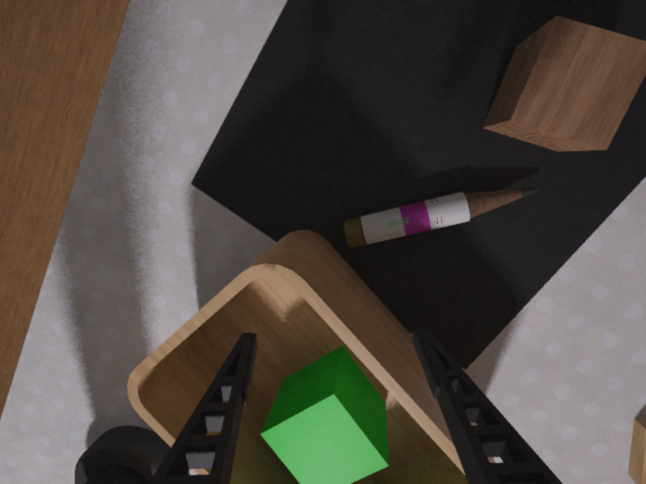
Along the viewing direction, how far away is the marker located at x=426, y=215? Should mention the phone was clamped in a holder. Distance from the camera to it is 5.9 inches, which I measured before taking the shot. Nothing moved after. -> 5.9 inches
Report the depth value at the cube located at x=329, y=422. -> 5.8 inches
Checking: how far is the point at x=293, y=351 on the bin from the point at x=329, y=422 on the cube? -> 1.8 inches
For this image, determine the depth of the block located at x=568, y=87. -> 4.5 inches
